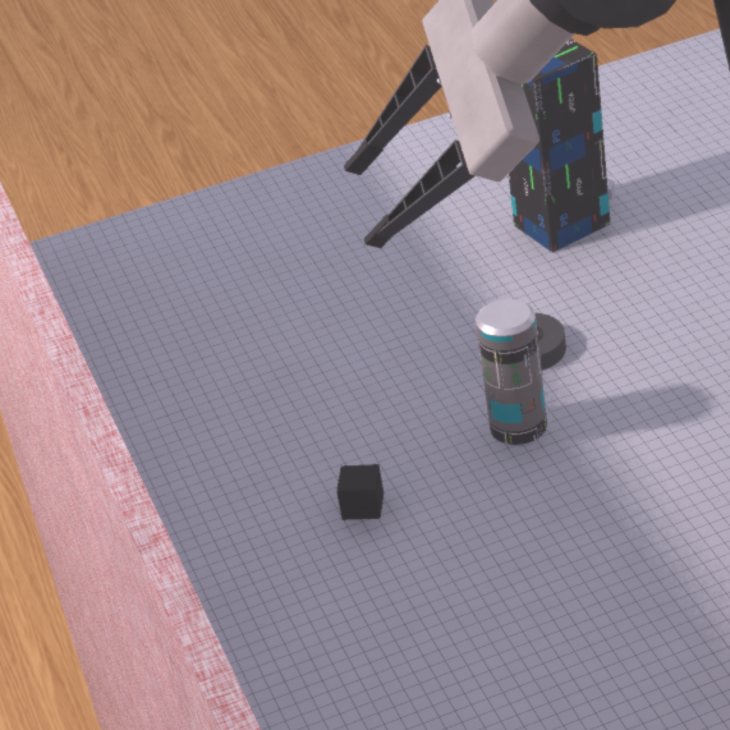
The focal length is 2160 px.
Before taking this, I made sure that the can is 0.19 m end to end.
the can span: 0.19 m
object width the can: 0.07 m
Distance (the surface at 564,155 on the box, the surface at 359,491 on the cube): 0.62 m
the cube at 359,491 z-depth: 2.58 m
